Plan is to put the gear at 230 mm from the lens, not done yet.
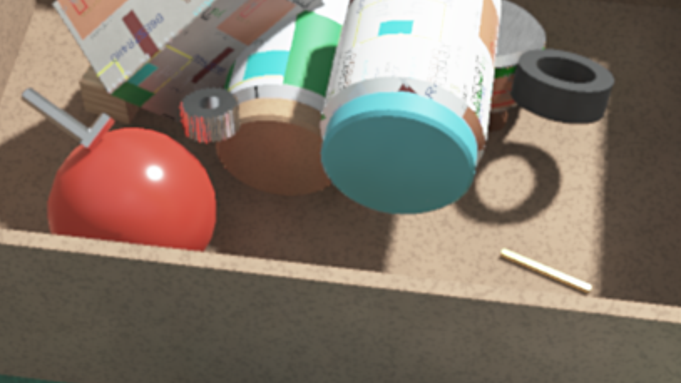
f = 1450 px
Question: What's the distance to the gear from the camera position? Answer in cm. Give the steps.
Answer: Real size ≈ 2.8 cm
Endpoints: (181, 114), (238, 114)
Size in the image = 238 - 181 = 57 px
Distance = focal length * real size / size in the image = 1450 * 2.8 / 57 = 71.2 cm
